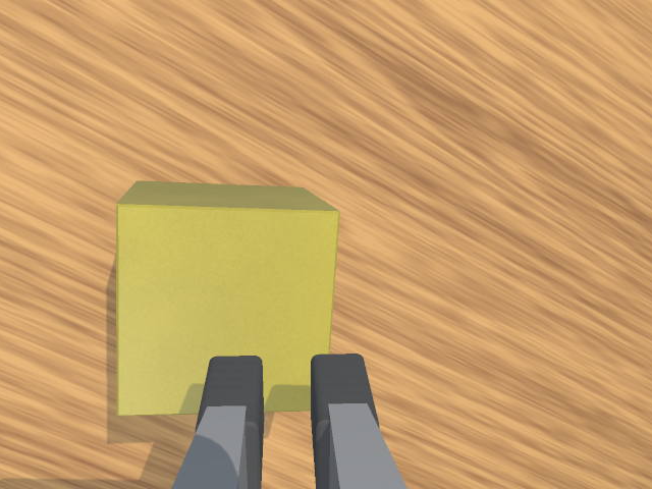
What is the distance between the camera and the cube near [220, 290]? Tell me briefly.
About 14.2 cm from the camera.

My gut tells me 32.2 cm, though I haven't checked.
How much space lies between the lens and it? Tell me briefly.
Roughly 14.2 cm from the viewpoint.

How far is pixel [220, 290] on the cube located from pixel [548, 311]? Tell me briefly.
About 13.4 cm, straight-line.

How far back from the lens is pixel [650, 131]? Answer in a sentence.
Its depth is about 21.6 cm.

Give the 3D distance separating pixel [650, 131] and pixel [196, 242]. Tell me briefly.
Around 16.8 cm, point to point.

